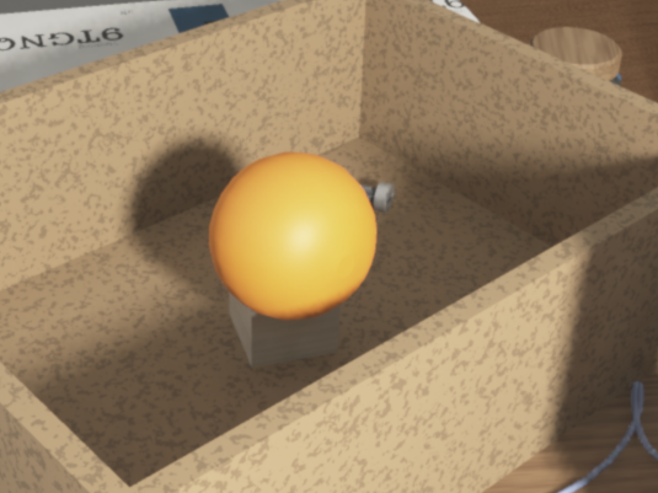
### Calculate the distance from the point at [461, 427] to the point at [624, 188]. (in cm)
22

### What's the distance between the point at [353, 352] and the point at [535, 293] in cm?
15.9

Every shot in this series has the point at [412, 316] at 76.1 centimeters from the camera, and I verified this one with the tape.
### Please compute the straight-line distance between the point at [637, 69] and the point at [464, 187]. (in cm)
249.5

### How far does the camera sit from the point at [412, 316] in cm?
76.1

